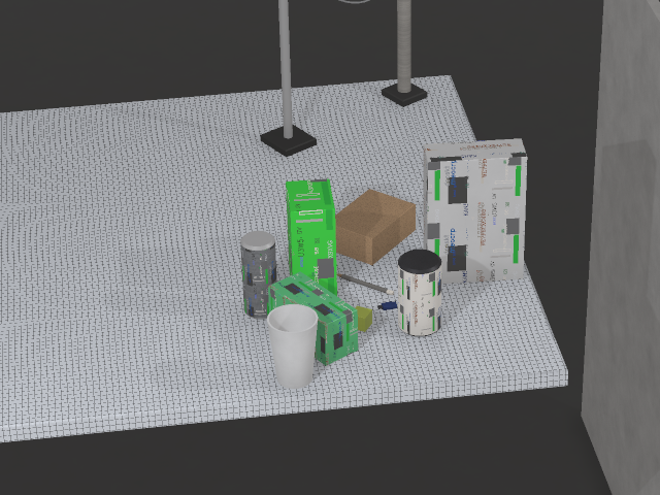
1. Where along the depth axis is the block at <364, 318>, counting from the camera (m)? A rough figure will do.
3.1
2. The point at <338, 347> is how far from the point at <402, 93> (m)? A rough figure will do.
0.8
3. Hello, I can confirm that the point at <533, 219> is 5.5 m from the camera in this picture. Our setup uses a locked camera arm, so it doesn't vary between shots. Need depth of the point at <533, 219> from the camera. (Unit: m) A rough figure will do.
5.5
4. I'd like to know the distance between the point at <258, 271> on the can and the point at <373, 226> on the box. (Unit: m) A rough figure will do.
0.3
